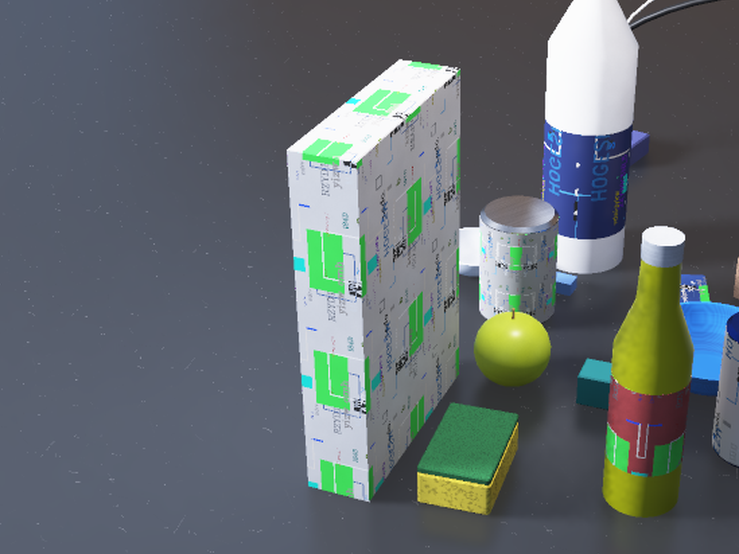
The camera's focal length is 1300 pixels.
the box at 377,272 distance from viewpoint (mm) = 946
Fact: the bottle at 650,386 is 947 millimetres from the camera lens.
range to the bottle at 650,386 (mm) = 947
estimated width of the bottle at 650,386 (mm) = 59
